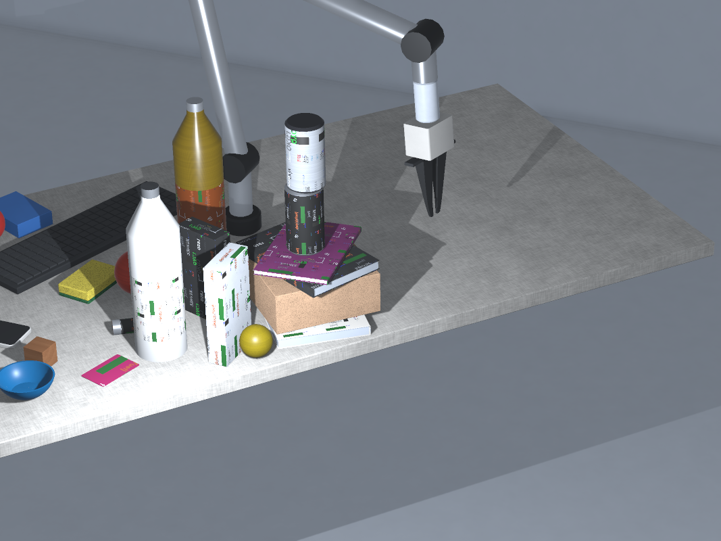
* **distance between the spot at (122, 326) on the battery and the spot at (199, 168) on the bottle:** 1.1 feet
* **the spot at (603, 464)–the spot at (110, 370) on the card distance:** 5.6 feet
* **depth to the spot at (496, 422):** 16.3 feet
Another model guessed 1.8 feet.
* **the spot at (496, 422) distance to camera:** 16.3 feet
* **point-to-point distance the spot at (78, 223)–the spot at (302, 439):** 4 feet
